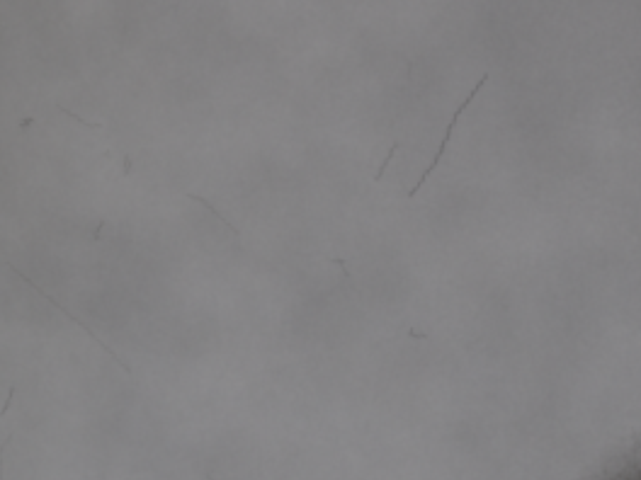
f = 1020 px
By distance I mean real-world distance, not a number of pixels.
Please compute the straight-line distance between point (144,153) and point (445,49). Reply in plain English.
Approximately 0.082 m.
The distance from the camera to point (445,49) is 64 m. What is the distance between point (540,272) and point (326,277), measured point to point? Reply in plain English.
0.051 m or so.
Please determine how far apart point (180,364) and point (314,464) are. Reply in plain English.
Just about 0.042 m.
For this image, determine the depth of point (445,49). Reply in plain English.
That 64 m doesn't fit this picture. I'd estimate 0.228 m.
